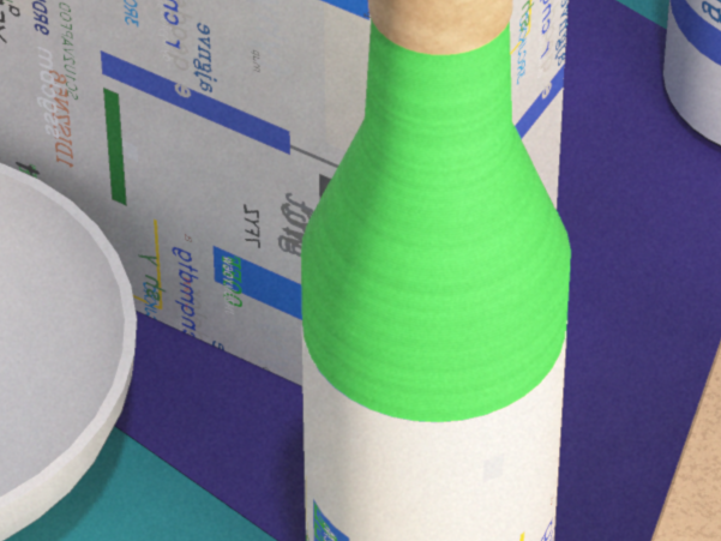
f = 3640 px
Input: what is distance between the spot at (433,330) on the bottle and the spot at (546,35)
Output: About 12.9cm.
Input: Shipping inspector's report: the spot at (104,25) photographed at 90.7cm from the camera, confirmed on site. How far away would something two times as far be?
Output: 181.4cm.
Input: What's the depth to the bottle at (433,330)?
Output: About 78.8cm.
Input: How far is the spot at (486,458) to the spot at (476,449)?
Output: About 0.5cm.
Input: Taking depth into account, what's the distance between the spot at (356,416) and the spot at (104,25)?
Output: About 14.6cm.
